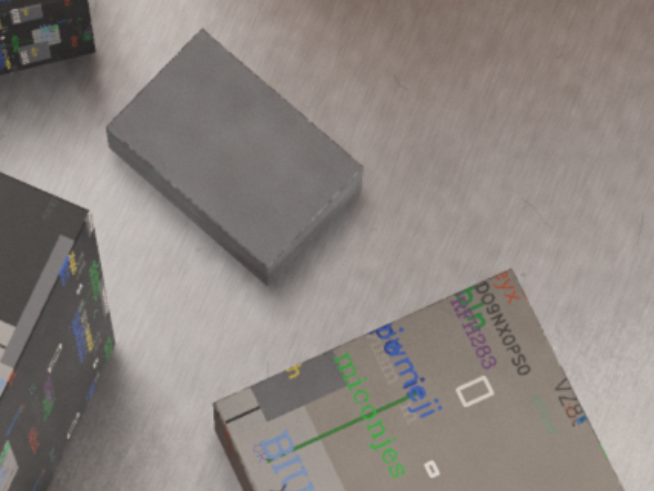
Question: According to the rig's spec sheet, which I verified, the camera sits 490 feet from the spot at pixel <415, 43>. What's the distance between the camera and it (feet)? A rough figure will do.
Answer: About 5 feet, going by the photo. Is 490 feet a typo?

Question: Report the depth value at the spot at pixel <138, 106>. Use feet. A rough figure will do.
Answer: Estimated at 5 feet.

